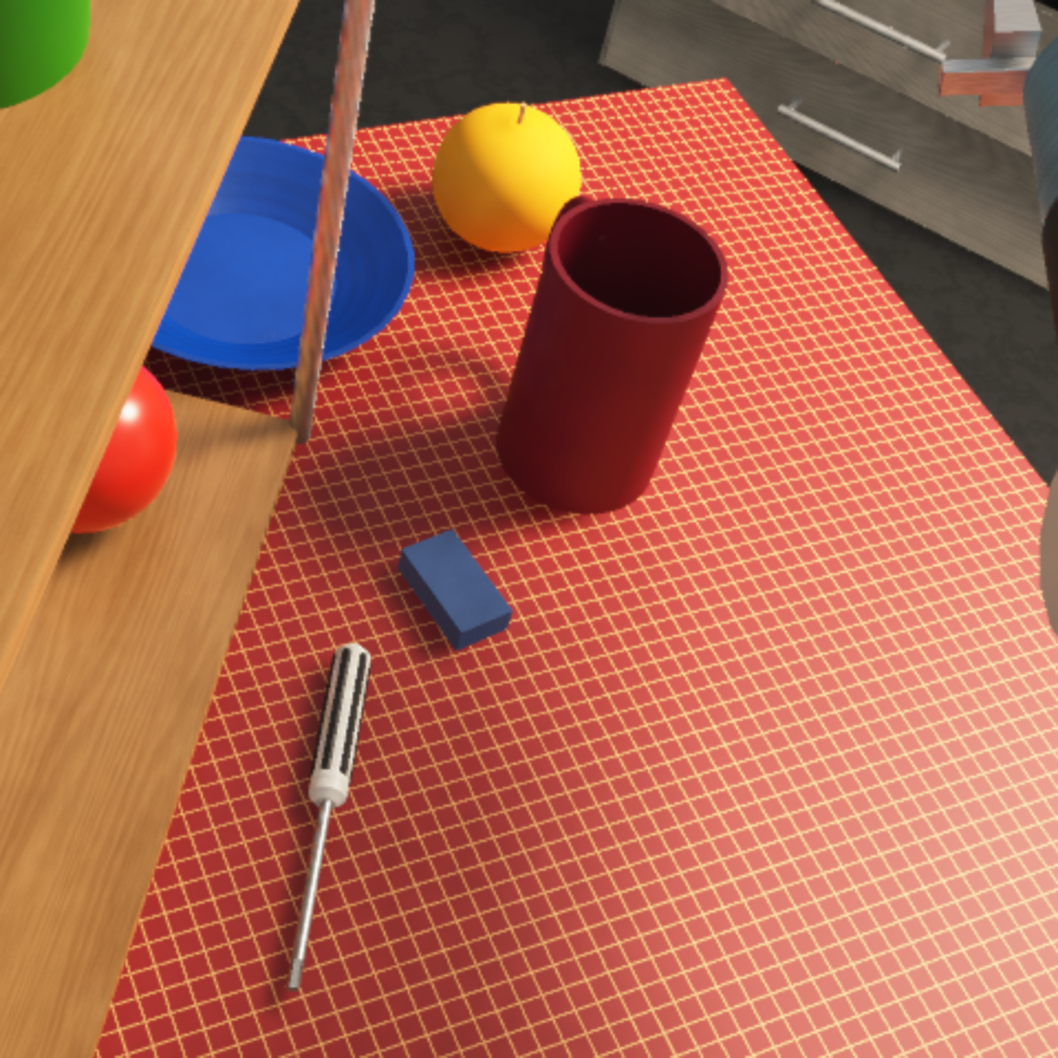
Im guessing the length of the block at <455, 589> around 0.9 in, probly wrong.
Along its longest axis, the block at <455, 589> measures 1.8 in.
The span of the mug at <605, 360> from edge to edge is 2.7 in.
